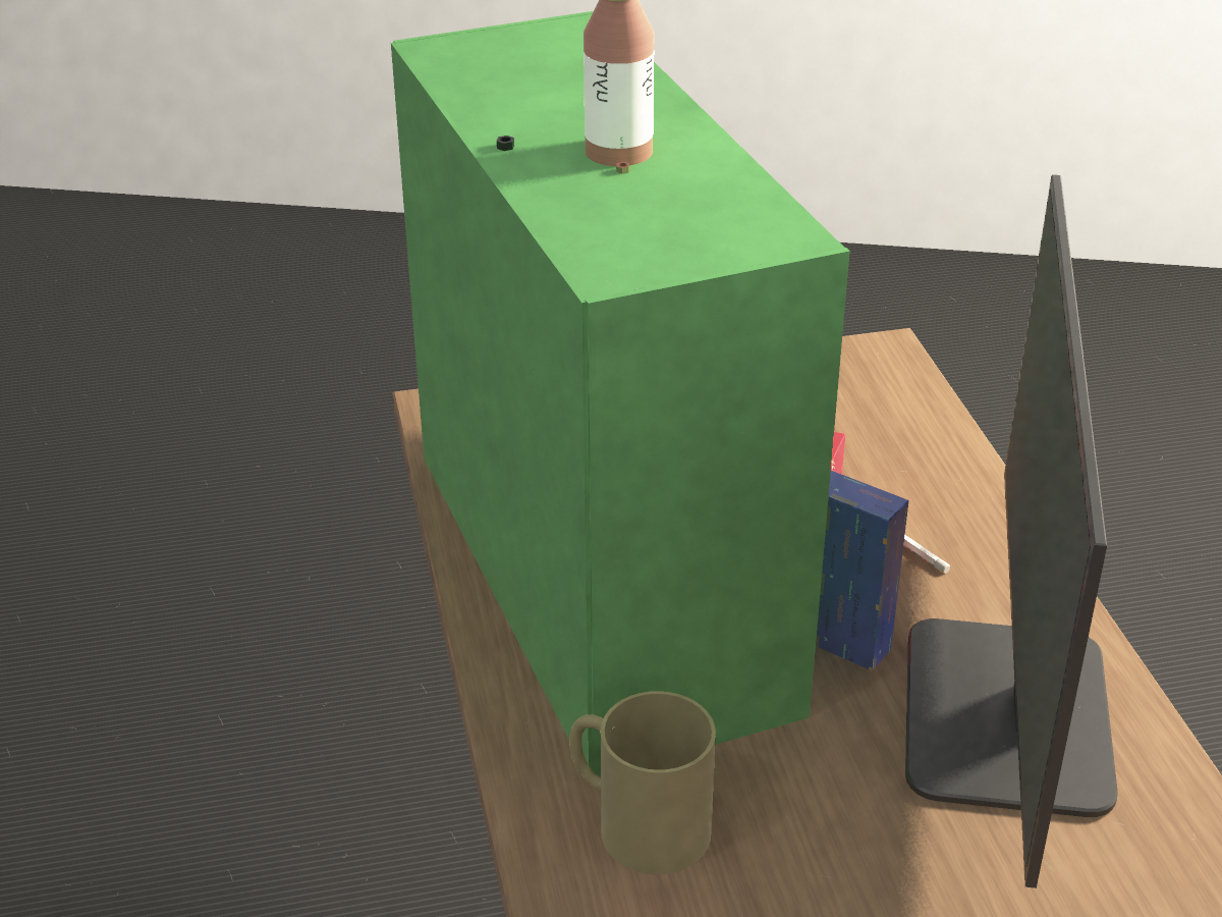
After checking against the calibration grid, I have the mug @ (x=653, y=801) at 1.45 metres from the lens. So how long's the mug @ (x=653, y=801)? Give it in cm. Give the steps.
Distance ~ 145.0 cm (from the question)
Edges: (627, 698), (689, 865)
Span in the image = sqrt((689 - 627)**2 + (865 - 698)**2) = 178 px
Focal length ~ 1750 px
True span = distance * span in the image / focal length = 145.0 * 178 / 1750 = 14.7 cm
